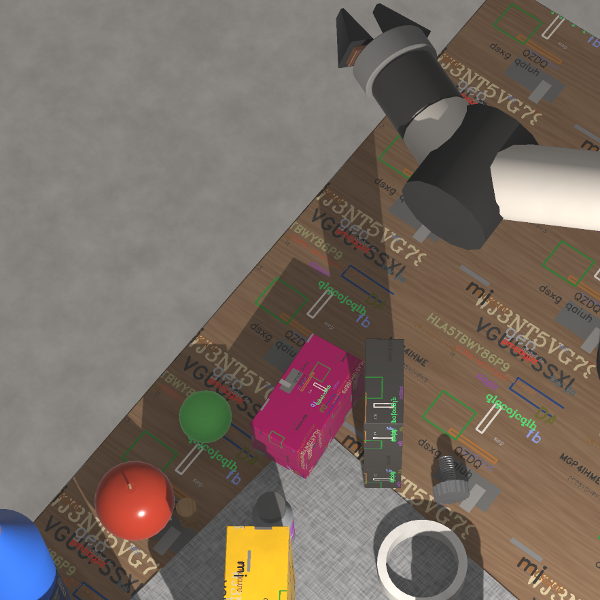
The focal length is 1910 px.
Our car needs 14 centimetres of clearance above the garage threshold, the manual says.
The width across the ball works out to 6 centimetres.
